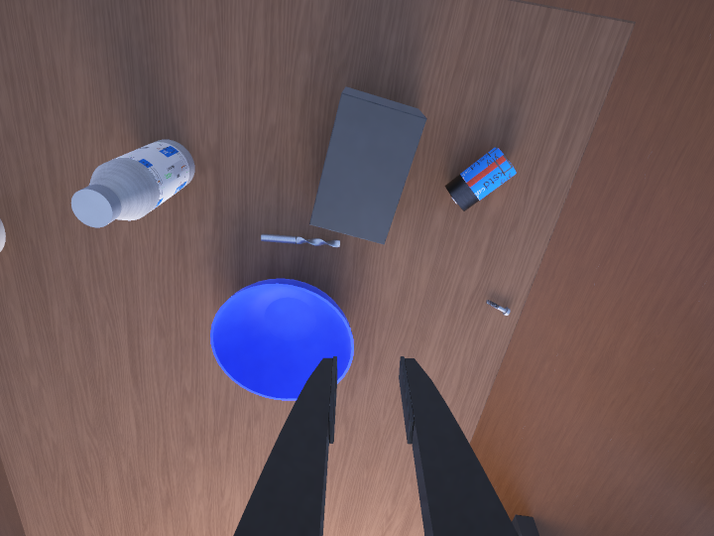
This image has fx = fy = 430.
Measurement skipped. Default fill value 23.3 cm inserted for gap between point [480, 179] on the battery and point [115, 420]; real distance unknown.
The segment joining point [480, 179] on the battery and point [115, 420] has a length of 58.9 cm.
